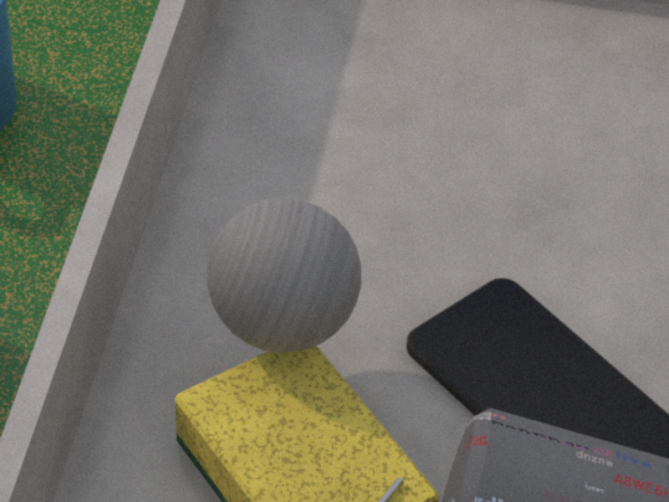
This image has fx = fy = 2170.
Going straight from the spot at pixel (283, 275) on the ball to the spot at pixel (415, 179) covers 19.5 cm.
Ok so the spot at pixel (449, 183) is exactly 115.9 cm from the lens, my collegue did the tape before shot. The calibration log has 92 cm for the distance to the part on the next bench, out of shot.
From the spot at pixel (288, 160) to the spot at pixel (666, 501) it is 33.9 cm.
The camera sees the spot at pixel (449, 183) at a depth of 115.9 cm.
